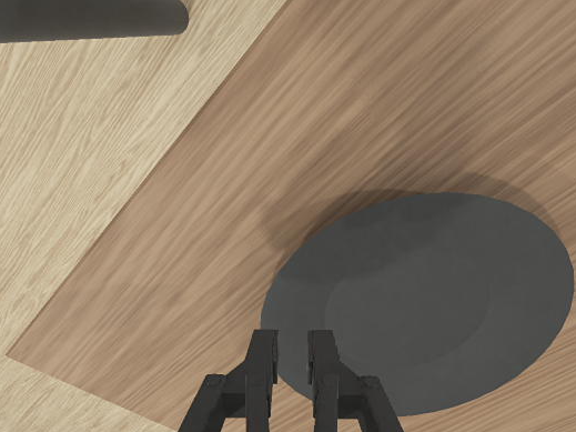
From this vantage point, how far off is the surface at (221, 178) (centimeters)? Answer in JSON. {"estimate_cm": 17}
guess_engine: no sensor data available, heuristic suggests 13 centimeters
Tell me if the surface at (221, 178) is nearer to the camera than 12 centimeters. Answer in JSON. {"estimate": false}
